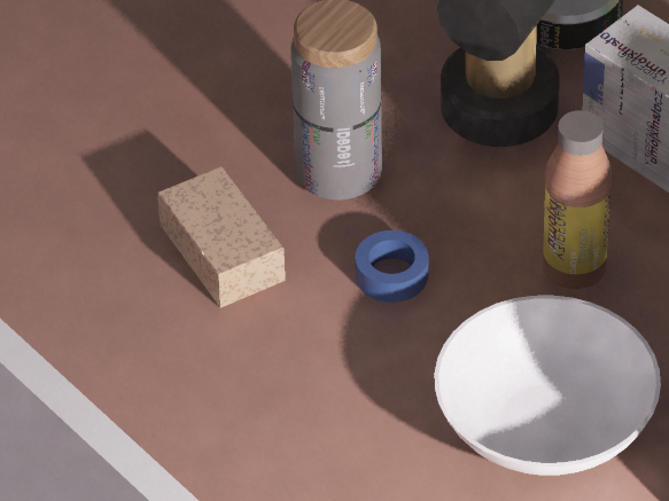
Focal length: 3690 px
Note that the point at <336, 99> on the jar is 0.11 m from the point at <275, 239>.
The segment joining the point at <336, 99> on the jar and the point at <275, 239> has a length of 0.11 m.
